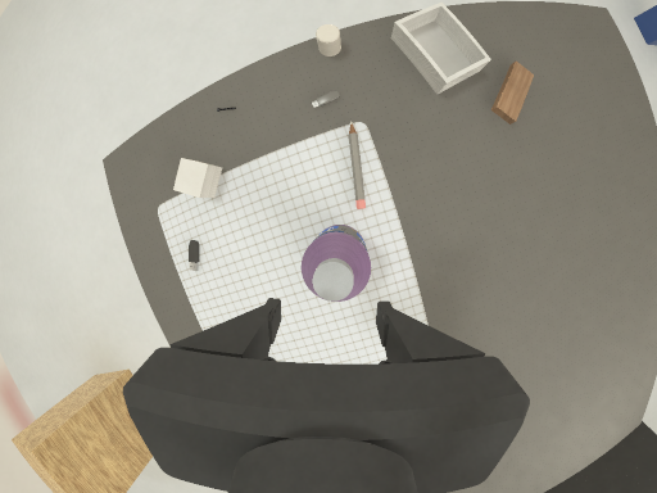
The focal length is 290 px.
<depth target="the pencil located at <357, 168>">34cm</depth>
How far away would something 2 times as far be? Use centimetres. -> 68cm
